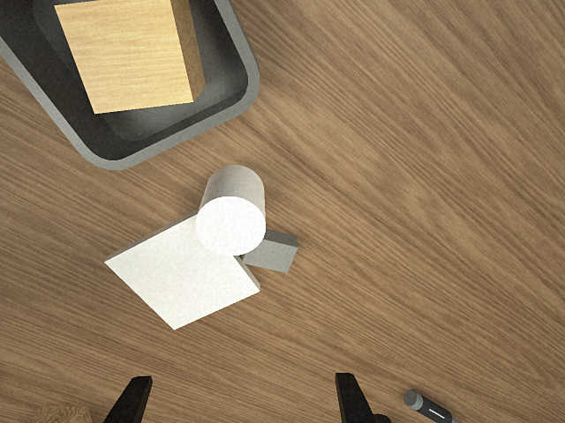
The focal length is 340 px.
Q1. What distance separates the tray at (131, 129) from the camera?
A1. ~8.8 inches.

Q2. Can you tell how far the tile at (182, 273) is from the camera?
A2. ~10.9 inches.

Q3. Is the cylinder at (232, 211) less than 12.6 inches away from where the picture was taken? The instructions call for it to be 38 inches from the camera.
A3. Yes.

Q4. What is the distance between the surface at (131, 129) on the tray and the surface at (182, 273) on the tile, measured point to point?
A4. ~4.7 inches.

